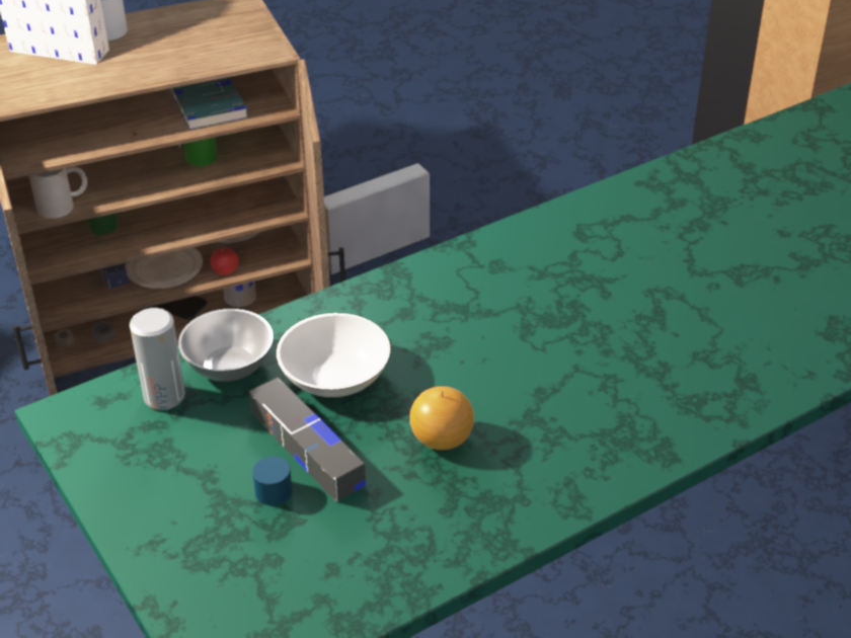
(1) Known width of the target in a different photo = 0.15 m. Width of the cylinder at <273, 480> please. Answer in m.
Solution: 0.04 m
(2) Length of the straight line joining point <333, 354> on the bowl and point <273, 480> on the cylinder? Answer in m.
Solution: 0.27 m
